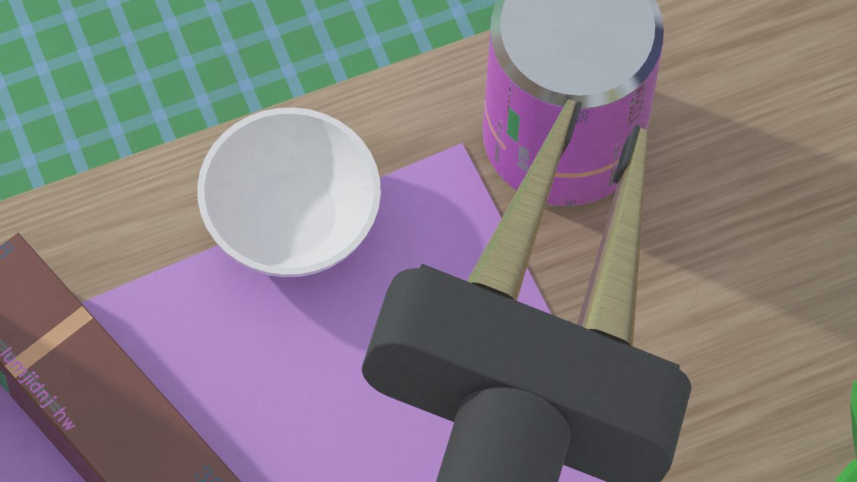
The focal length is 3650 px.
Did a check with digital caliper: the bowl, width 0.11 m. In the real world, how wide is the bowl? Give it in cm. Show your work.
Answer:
Physical size = 11.0 cm (from the question)
Answer: 11.0 cm
